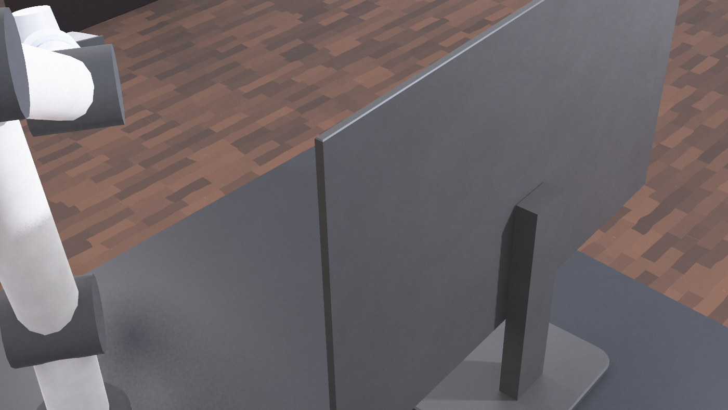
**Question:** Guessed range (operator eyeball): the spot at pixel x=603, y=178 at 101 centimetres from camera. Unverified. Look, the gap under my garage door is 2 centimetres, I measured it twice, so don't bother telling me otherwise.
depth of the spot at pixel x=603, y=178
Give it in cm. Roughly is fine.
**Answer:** Around 116 centimetres.

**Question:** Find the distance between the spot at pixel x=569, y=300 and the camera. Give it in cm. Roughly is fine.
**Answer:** Around 128 centimetres.

